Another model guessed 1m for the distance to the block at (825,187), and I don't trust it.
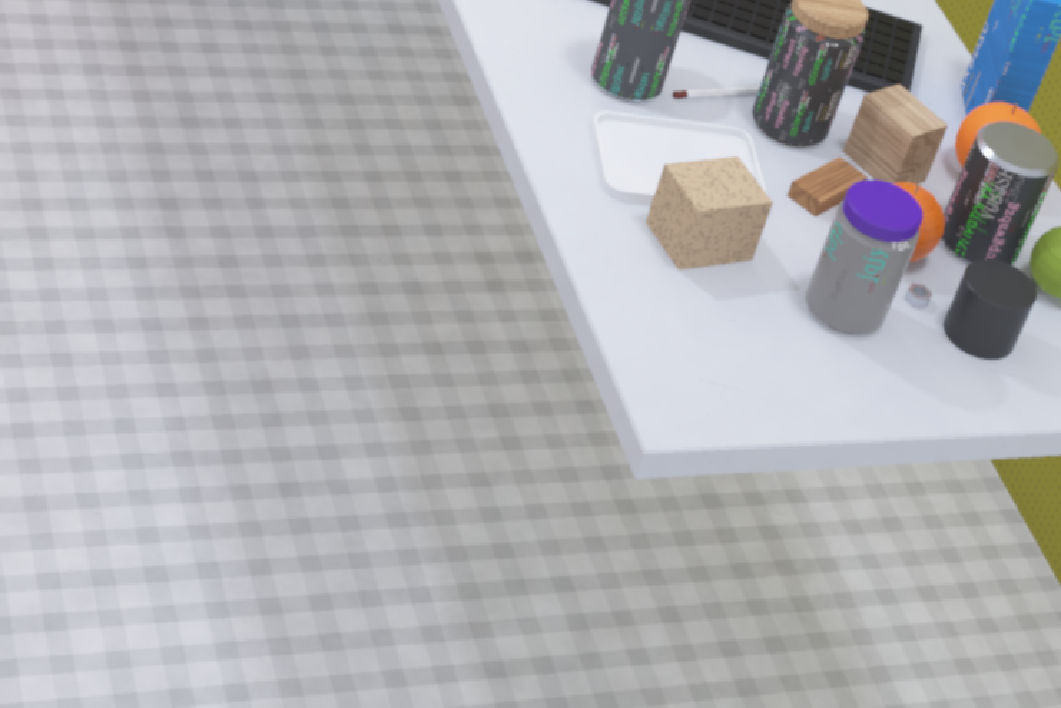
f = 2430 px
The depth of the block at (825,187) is 2.1m.
